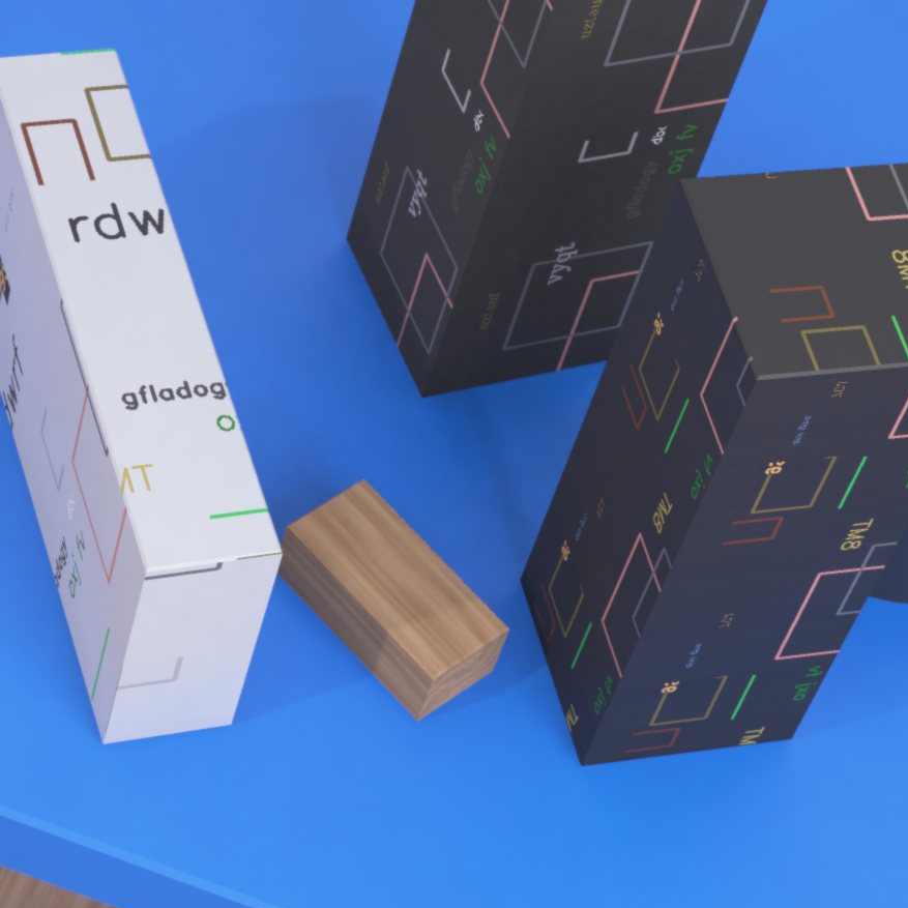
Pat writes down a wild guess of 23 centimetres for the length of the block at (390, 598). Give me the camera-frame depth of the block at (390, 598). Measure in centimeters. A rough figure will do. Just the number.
104

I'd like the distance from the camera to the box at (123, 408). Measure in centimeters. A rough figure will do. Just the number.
98

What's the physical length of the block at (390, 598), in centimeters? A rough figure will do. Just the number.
7

